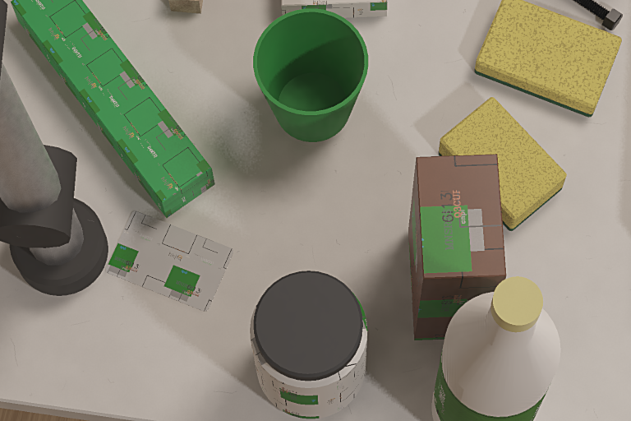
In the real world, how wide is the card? I'd estimate 5.3 cm.
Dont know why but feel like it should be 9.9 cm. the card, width Probably around 5.3 cm.
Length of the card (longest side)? It's 8.5 cm long.
